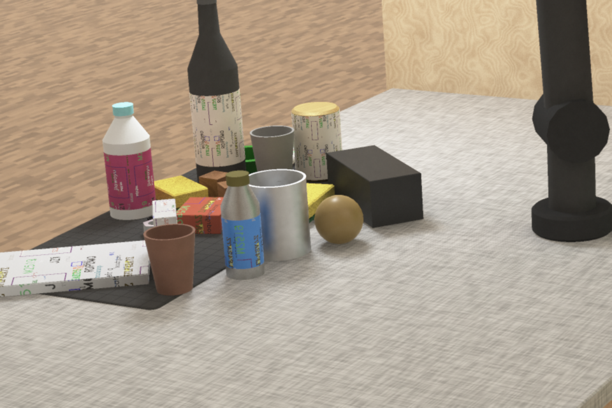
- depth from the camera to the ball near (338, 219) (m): 2.31
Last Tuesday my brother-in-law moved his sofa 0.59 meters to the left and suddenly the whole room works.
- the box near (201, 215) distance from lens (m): 2.41
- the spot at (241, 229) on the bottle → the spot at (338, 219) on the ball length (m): 0.16
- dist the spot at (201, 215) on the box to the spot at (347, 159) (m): 0.23
